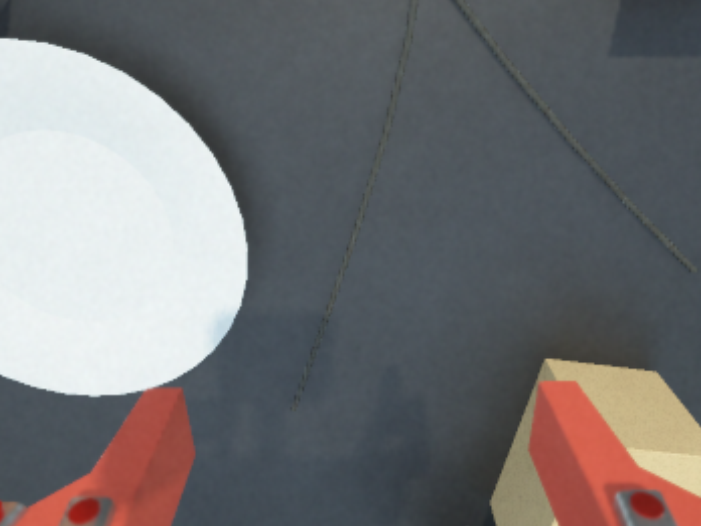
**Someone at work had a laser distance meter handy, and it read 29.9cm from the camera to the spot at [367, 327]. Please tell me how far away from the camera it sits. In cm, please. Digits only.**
29.9

